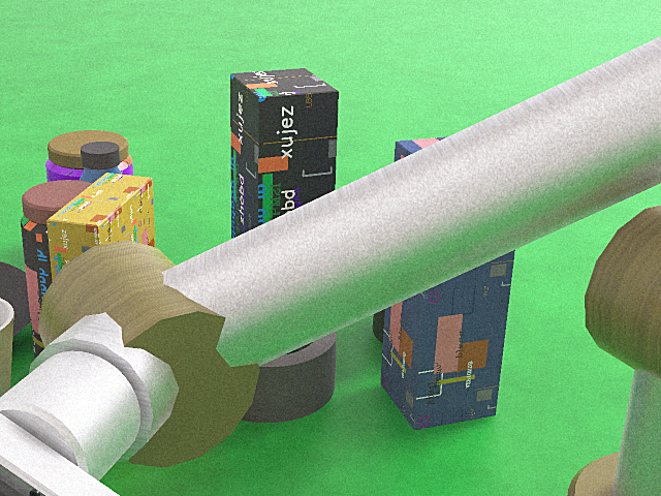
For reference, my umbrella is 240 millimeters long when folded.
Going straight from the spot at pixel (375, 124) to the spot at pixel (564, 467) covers 784 millimeters.
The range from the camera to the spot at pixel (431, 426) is 752 millimeters.
